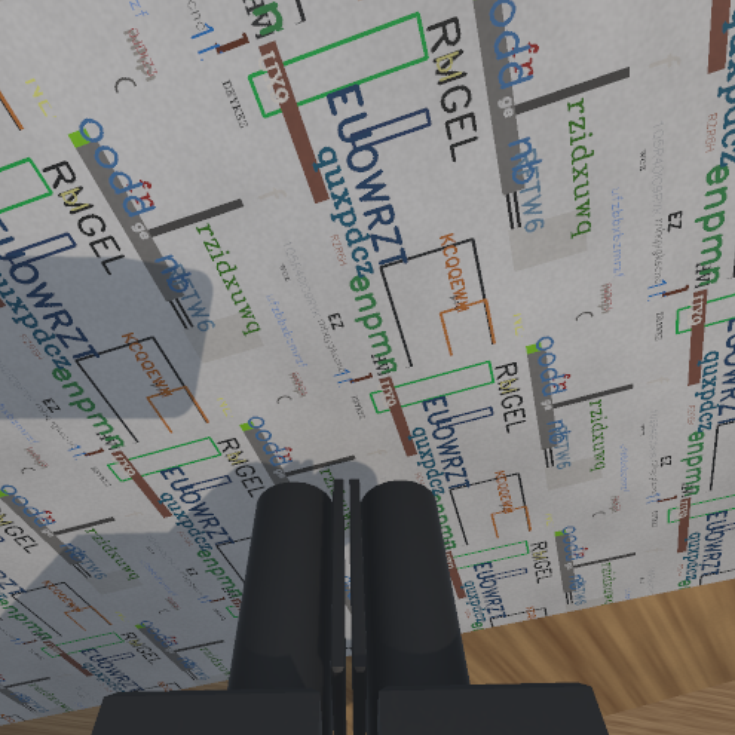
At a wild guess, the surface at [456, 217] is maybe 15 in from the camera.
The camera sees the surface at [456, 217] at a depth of 3.3 in.
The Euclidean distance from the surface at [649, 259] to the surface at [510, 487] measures 2.1 in.
